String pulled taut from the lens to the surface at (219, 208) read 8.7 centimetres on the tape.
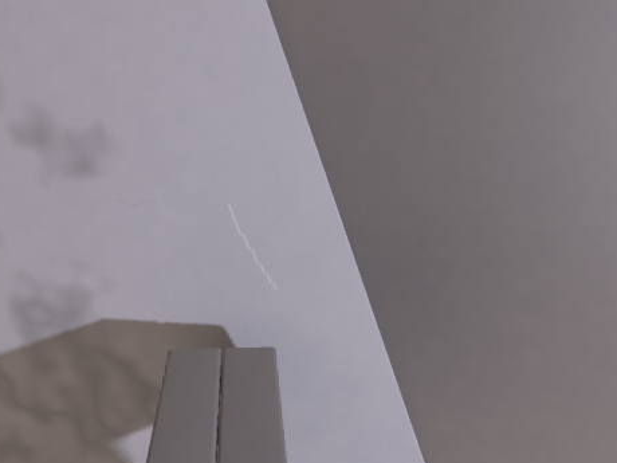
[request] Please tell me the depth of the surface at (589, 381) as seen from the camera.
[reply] approx. 8.8 centimetres
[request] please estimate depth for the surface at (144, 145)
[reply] approx. 8.6 centimetres
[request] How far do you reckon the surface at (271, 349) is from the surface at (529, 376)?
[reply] approx. 3.6 centimetres
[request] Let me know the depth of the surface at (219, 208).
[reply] 8.7 centimetres
